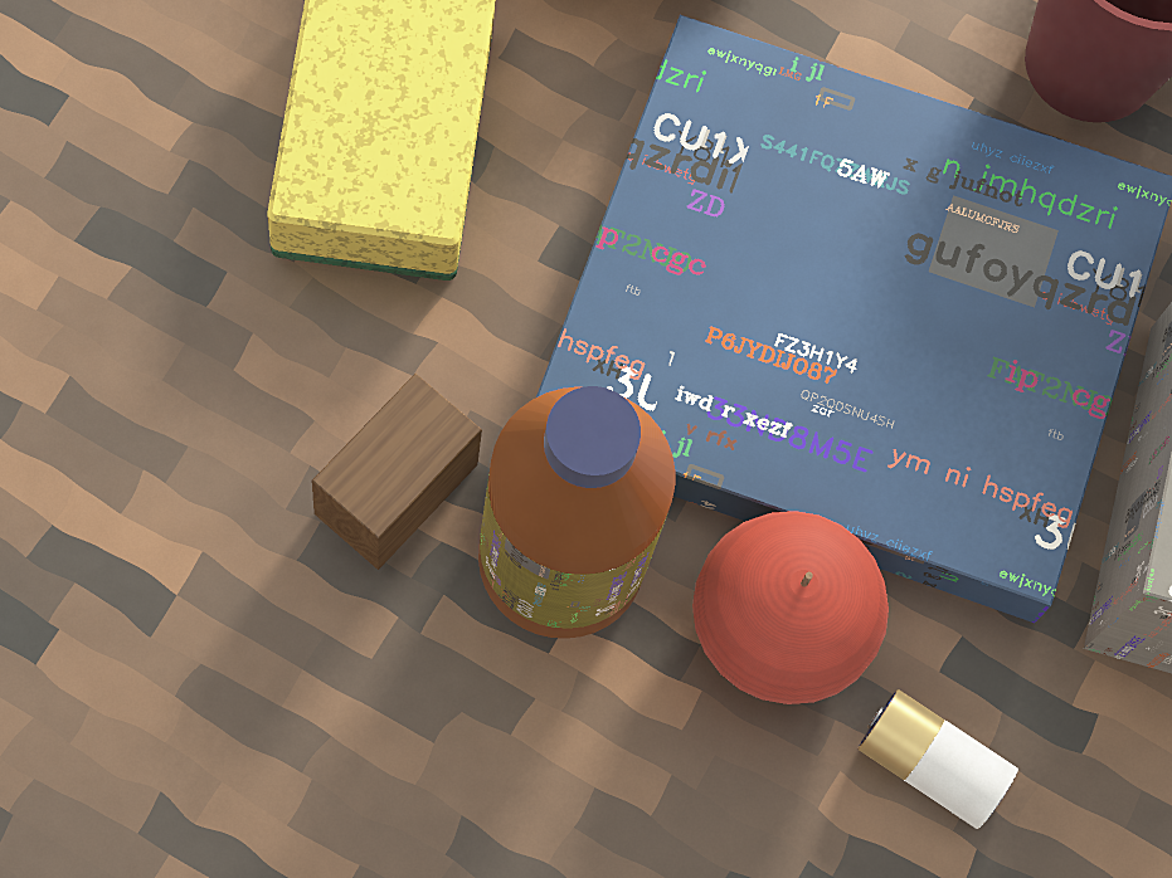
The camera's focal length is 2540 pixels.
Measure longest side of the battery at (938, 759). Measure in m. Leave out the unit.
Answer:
0.051
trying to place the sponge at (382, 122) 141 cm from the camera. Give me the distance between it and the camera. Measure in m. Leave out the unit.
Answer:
0.956
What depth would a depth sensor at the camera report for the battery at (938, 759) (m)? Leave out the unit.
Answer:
0.888
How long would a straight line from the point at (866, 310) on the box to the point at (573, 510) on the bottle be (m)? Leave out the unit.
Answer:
0.185
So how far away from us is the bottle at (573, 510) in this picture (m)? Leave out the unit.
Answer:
0.821
